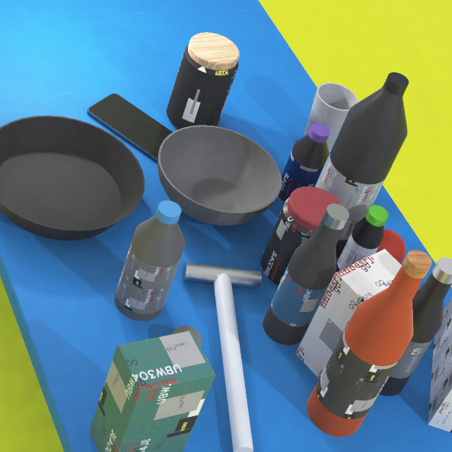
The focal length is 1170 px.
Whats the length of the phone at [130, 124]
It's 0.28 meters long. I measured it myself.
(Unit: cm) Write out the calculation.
True span ≈ 28.0 cm (given)
So the length is 28.0 cm.
